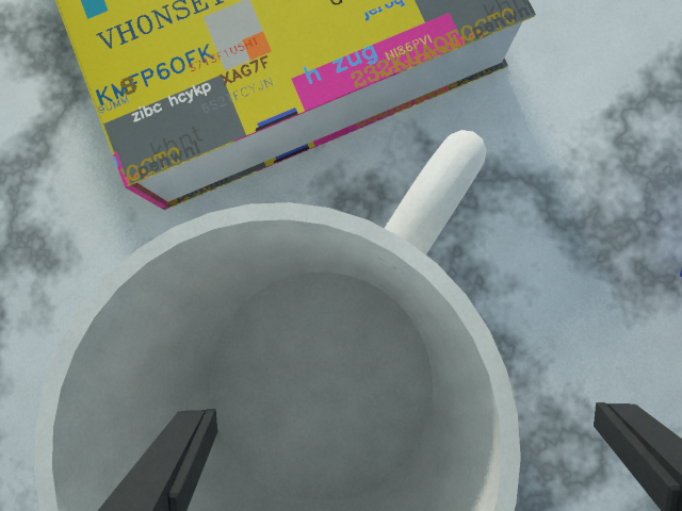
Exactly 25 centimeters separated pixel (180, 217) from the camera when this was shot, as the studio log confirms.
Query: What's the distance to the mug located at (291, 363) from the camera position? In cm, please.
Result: 23.5 centimeters.
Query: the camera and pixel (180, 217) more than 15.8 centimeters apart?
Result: Yes.
